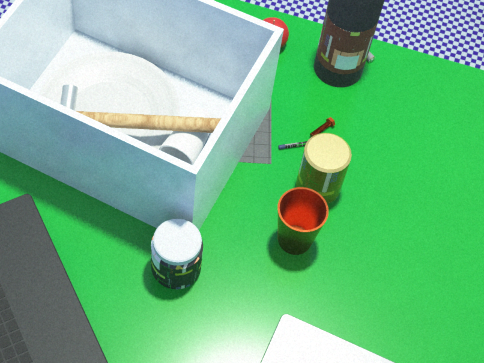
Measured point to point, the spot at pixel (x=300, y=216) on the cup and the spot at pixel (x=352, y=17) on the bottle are 0.33 m apart.
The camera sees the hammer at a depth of 1.57 m.
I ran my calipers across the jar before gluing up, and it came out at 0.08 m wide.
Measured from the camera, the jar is 1.51 m away.
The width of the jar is 0.08 m.
